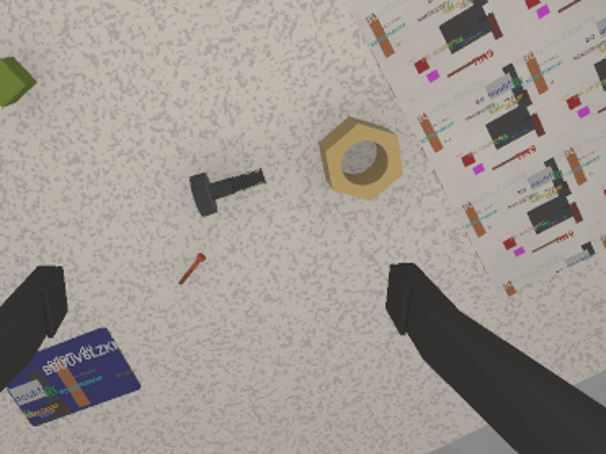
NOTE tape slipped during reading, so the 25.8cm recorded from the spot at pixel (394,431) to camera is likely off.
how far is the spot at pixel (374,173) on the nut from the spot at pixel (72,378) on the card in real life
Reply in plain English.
Straight-line distance, the spot at pixel (72,378) on the card to the spot at pixel (374,173) on the nut: 23.9cm.
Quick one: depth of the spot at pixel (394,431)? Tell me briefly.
The spot at pixel (394,431) sits 36.4cm from the camera.
